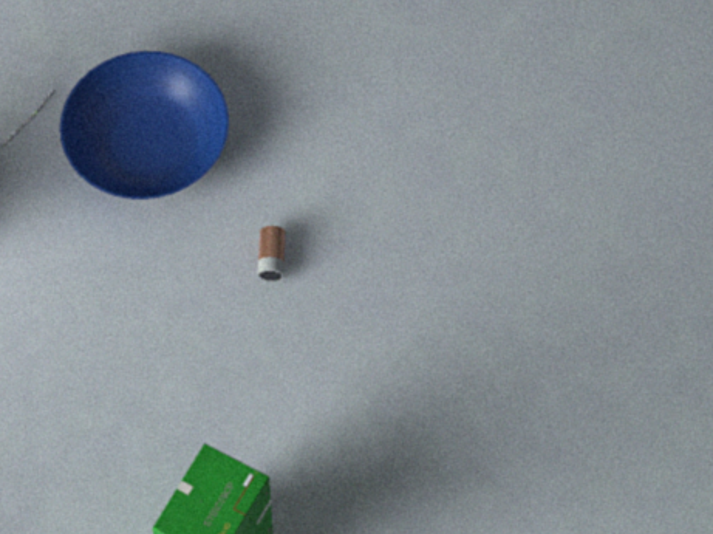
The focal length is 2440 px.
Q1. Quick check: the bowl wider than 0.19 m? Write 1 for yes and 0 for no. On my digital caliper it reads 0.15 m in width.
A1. 0

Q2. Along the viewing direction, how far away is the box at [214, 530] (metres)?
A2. The depth is 1.92 m.

